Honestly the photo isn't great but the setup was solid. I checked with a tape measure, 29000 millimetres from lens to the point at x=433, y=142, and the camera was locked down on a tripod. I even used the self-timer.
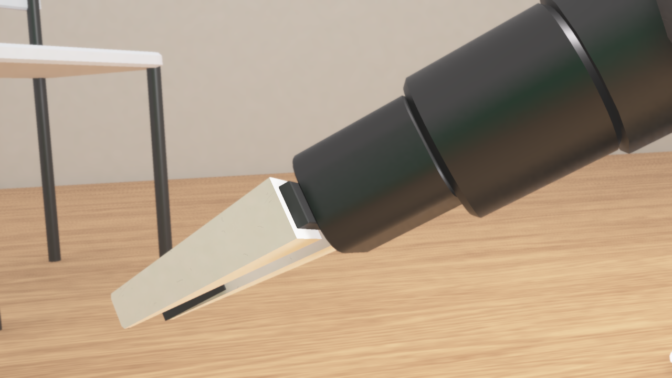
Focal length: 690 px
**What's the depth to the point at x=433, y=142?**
It looks closer to 271 millimetres, so I'd double-check that 29000 millimetres.

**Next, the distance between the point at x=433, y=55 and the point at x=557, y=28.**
Around 3570 millimetres

